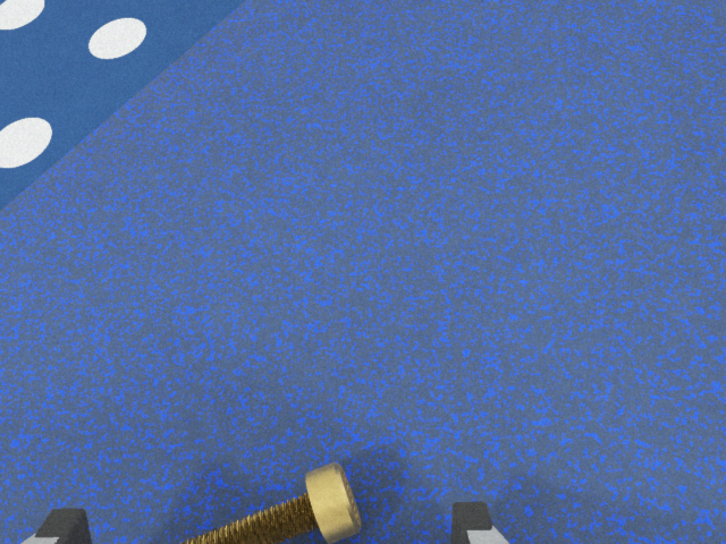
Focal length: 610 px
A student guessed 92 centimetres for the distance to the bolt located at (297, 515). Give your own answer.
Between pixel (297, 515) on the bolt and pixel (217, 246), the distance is 8 centimetres.
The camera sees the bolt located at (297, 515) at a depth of 13 centimetres.
